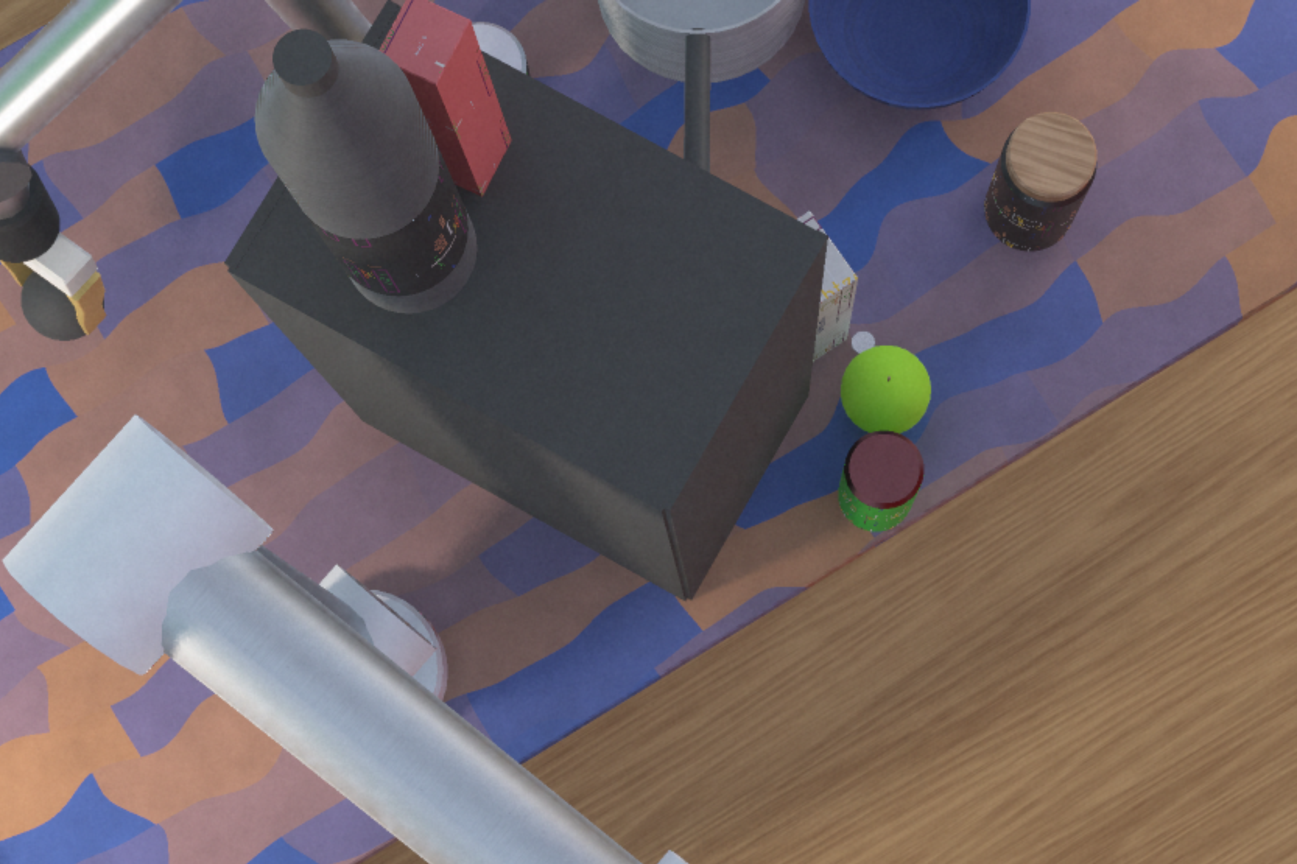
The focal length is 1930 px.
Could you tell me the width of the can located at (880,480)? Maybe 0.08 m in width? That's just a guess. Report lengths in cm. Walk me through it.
Distance ≈ 158.3 cm
Edges: (842, 471), (918, 490)
Size in pixels = √((918 − 842)² + (490 − 471)²) = 78 px
Physical size = distance × size in pixels ÷ focal length = 158.3 × 78 ÷ 1930 = 6.4 cm
